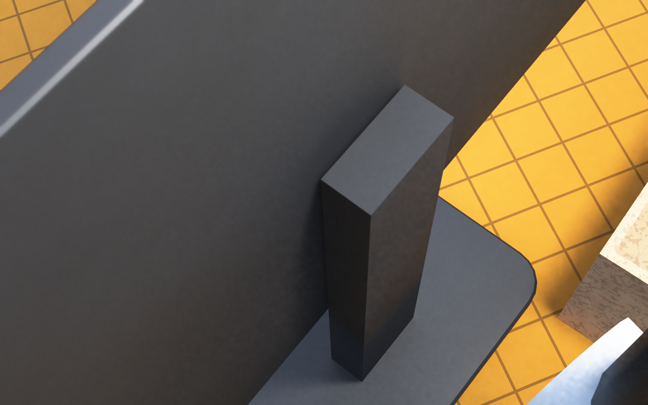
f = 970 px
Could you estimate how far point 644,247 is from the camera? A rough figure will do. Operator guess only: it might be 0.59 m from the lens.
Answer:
0.66 m
